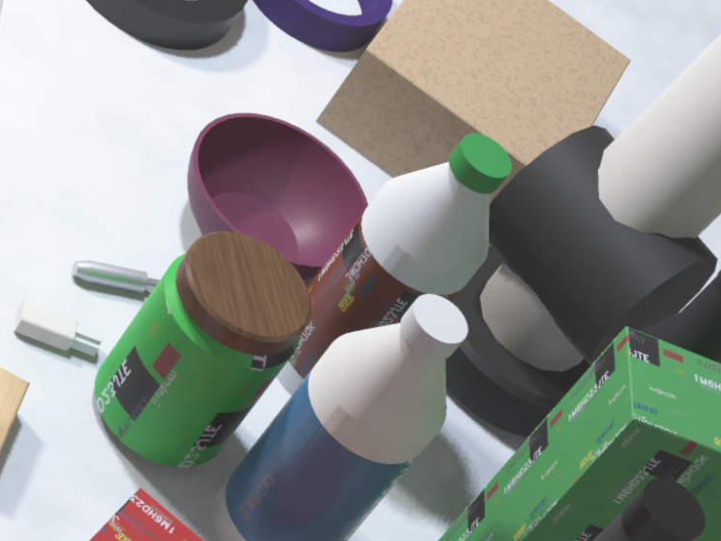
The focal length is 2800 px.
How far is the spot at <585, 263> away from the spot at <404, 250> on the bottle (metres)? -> about 0.13m
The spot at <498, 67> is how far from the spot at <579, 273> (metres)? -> about 0.22m
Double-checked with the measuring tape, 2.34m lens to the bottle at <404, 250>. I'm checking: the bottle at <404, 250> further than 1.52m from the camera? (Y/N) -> Y
